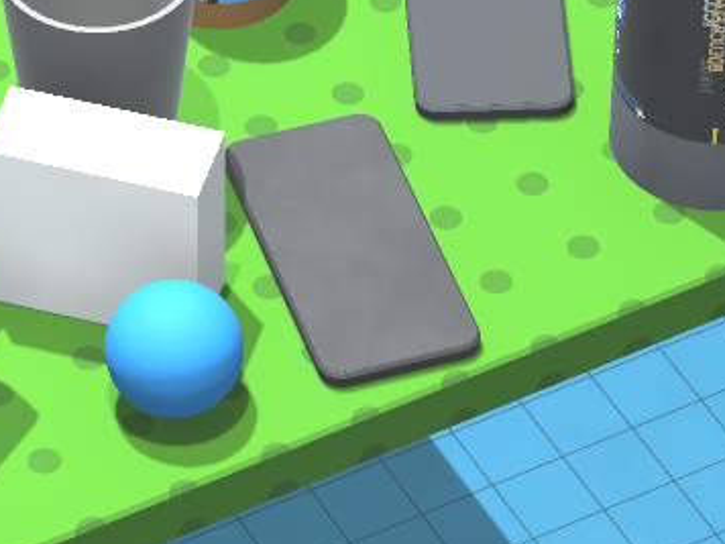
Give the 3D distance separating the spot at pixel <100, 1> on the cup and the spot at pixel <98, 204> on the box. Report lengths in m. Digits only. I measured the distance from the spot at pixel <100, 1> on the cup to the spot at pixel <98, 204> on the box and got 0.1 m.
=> 0.1
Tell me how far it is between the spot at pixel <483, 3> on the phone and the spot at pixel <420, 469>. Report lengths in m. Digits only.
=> 0.71
